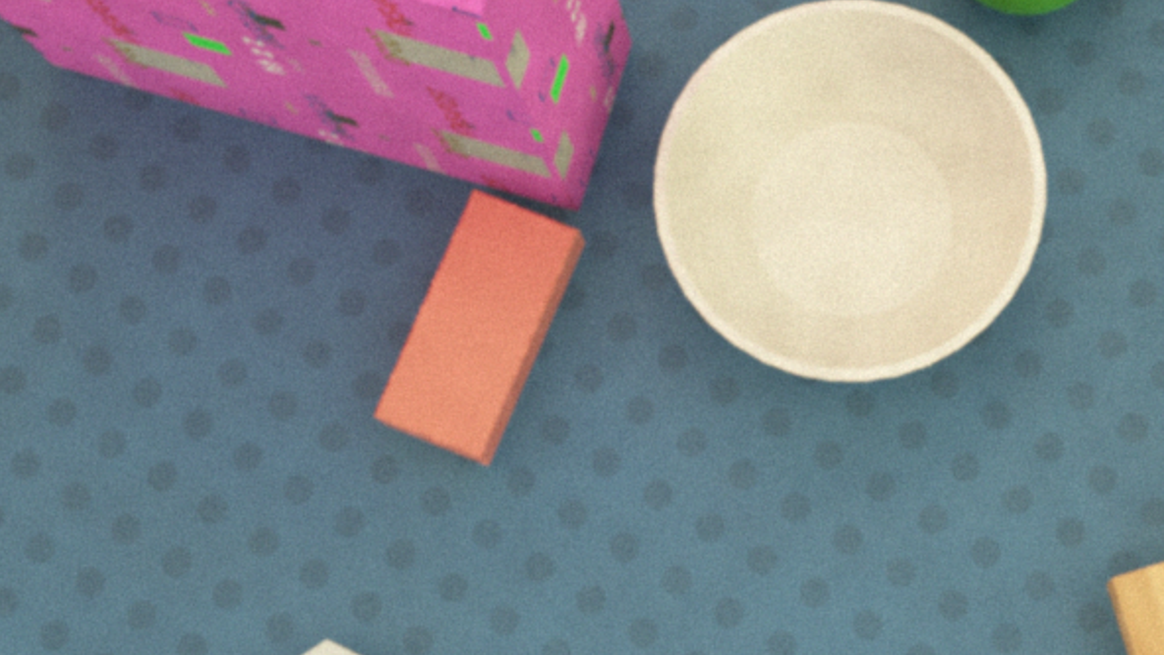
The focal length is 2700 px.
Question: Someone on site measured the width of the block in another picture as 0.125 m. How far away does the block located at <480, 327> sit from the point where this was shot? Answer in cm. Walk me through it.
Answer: True span ≈ 3.6 cm
Opposite edges: (425, 302), (536, 351)
Apparent span = √((536 − 425)² + (351 − 302)²) = 121 px
Depth = focal length × true span ÷ apparent span = 2700 × 3.6 ÷ 121 = 80.3 cm
